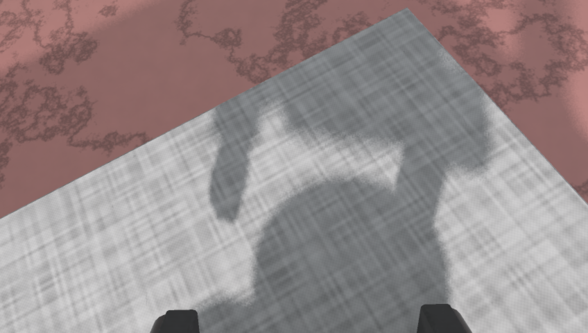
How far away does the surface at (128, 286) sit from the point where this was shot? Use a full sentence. Relative to the camera, the surface at (128, 286) sits at a depth of 0.178 m.
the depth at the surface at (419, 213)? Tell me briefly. The surface at (419, 213) sits 0.177 m from the camera.
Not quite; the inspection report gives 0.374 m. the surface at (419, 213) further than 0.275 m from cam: Yes
